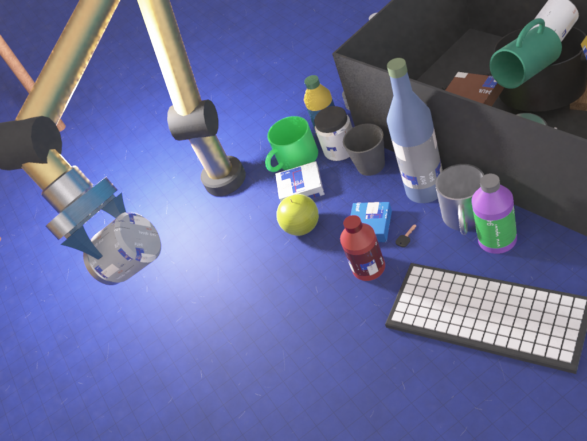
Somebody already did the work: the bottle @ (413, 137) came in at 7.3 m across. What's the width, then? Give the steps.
7.3 m can't be right, so I'll go by the picture.
Distance ≈ 120.6 cm
Endpoints: (391, 135), (432, 125)
Span in the image = √((432 - 391)² + (135 - 125)²) = 42 px
Focal length ≈ 700 px
Real span = distance × span in the image / focal length = 120.6 × 42 / 700 = 7.2 cm
